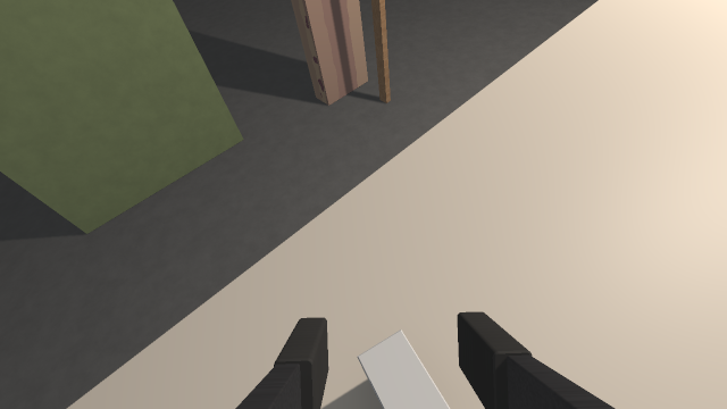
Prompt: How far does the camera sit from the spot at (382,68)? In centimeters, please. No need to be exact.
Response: The z-distance from the camera to the spot at (382,68) is 167 centimetres.

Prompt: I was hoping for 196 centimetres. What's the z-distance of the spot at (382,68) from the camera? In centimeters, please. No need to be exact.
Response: Seen from the camera, the spot at (382,68) lies at a depth of 167 centimetres.

